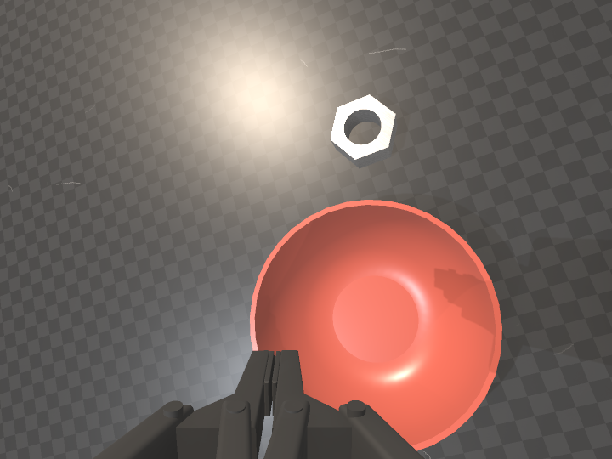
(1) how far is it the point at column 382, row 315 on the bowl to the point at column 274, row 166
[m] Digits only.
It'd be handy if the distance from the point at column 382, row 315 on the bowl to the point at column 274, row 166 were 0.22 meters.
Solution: 0.129
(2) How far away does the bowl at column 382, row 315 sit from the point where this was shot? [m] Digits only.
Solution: 0.269
